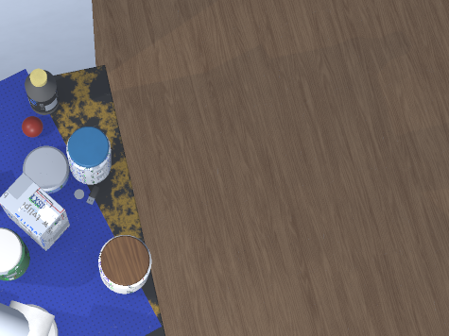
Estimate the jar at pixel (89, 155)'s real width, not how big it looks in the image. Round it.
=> Roughly 7 cm.
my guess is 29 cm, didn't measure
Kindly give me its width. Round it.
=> Roughly 7 cm.
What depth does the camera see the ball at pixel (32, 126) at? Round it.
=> Roughly 178 cm.
